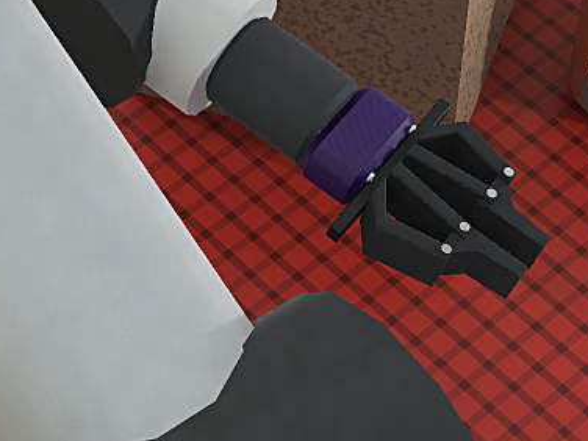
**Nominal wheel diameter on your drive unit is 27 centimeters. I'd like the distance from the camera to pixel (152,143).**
121.1 centimeters.

